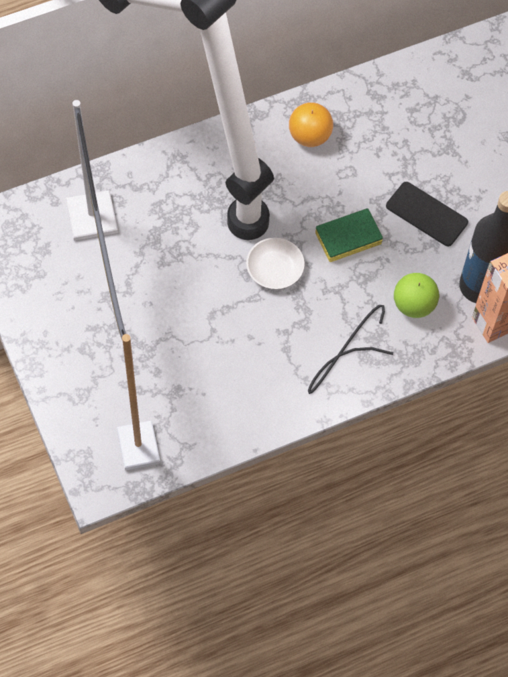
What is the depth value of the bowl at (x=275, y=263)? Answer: ~9.4 feet.
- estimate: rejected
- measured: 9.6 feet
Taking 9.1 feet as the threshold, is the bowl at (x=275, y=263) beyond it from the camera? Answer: Yes.
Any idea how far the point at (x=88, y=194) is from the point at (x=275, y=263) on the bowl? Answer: ~1.2 feet.
